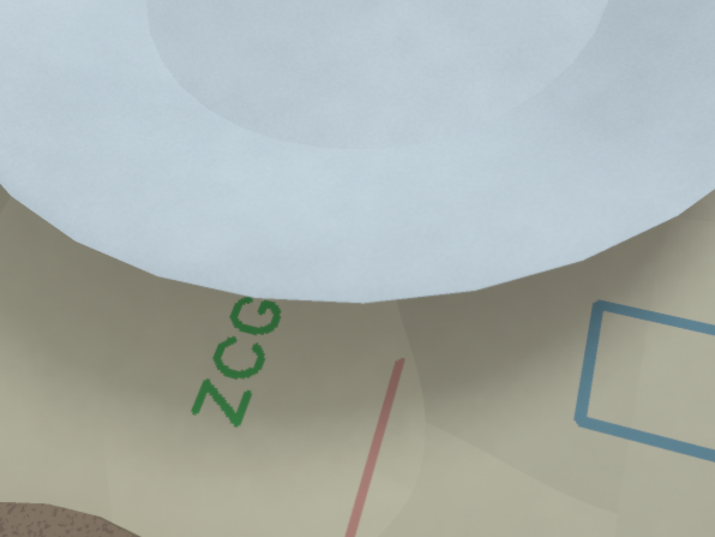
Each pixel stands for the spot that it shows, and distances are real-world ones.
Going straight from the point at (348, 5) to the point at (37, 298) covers 10.7 centimeters.
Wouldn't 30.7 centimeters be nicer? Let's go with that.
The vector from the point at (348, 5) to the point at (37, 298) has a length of 10.7 centimeters.
